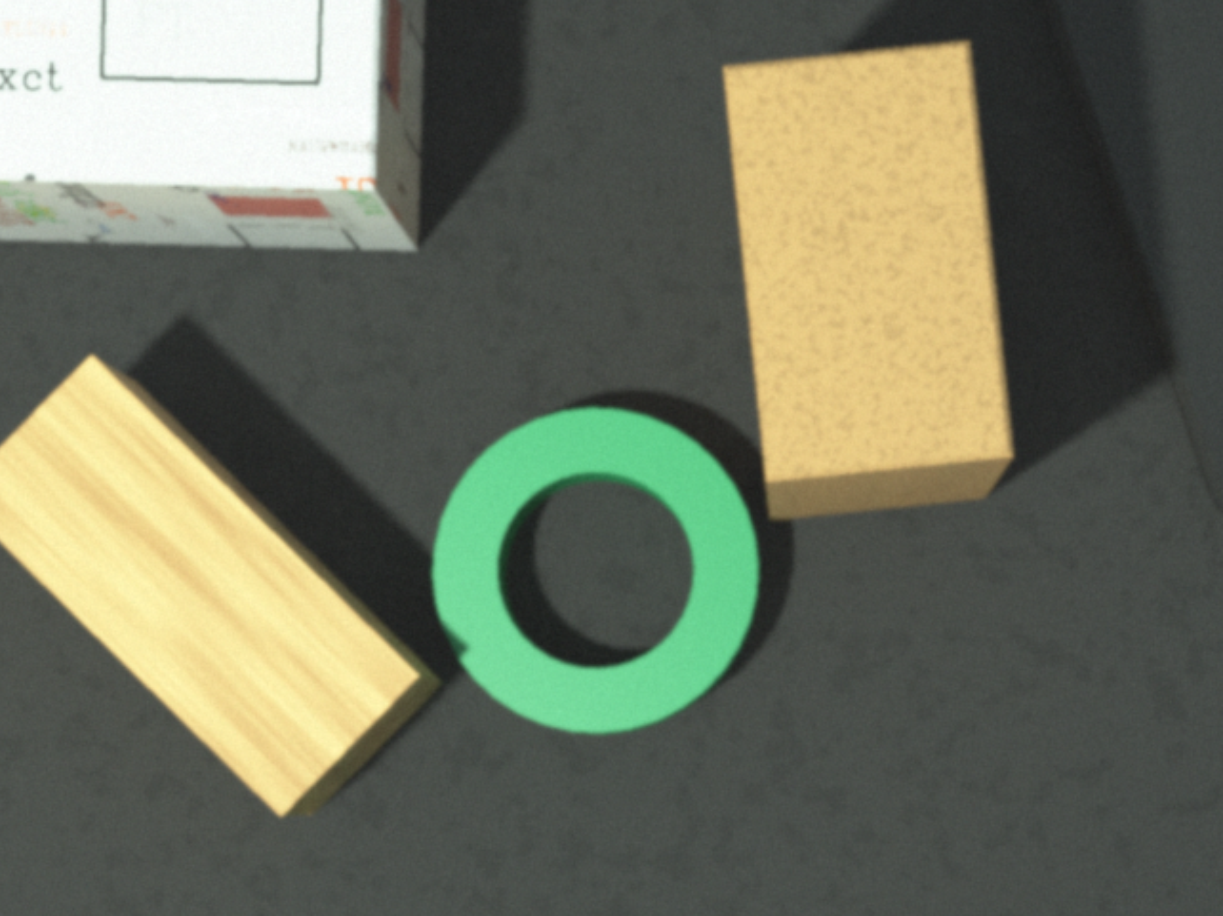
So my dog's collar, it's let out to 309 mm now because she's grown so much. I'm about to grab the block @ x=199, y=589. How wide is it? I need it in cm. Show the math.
Depth: about 62.8 cm
Opposite edges: (126, 662), (270, 515)
Apparent size = sqrt((270 - 126)^2 + (662 - 515)^2) = 206 px
Focal length: about 4030 px
Real size = depth * apparent size / focal length = 62.8 * 206 / 4030 = 3.2 cm
